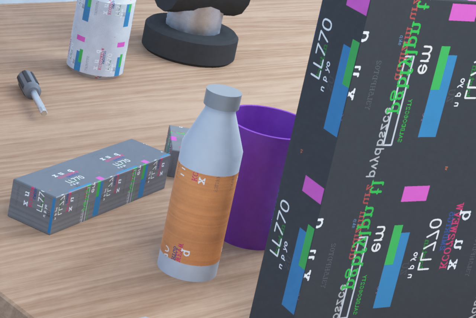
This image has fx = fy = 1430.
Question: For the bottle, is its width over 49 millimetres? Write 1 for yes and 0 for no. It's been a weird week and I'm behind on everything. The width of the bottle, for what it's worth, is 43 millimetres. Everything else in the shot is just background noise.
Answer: 0

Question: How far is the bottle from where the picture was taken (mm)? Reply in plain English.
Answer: 990 millimetres from the camera.

